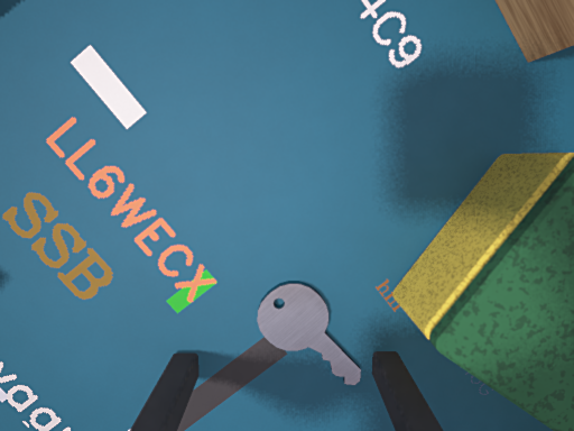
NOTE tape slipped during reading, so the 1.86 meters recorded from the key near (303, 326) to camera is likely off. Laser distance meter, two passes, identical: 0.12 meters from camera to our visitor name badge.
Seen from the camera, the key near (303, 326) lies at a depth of 0.12 meters.
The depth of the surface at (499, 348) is 0.09 meters.
